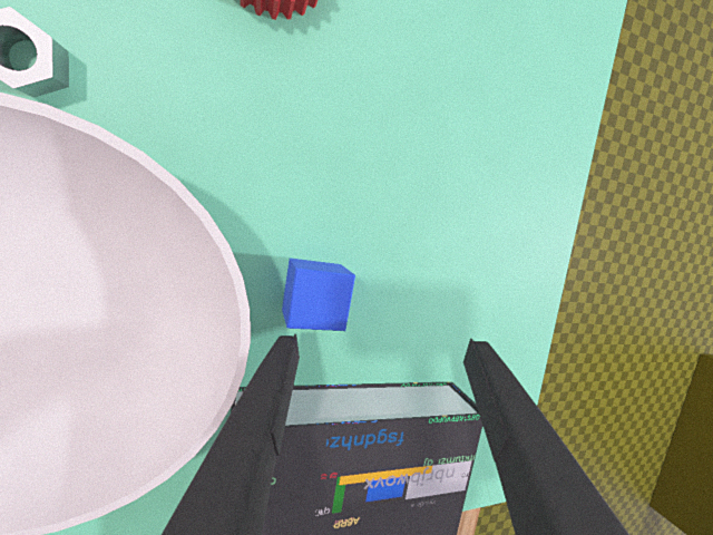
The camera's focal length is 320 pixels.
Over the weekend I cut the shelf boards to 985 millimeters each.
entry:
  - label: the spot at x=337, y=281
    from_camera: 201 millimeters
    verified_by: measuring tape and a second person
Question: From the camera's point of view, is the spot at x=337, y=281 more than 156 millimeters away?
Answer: Yes.

